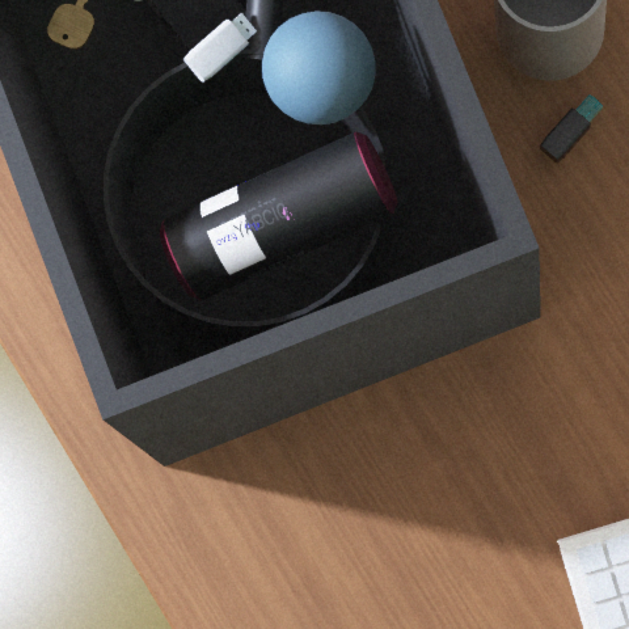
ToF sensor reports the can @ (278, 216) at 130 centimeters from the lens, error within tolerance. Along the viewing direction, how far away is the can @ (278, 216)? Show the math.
Distance from the camera = 130.0 cm (given)
There's nothing to calculate: the depth is 130.0 cm.
